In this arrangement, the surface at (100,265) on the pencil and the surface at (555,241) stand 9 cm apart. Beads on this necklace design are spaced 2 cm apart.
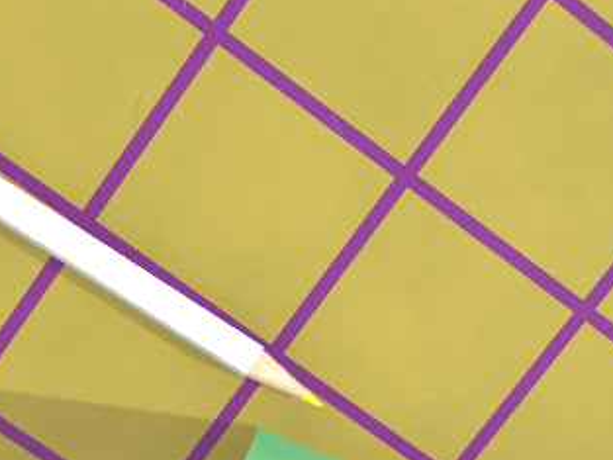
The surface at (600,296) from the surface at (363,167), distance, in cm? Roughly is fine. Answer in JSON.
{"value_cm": 5}
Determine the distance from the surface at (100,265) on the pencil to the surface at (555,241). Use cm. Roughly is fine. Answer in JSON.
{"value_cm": 9}
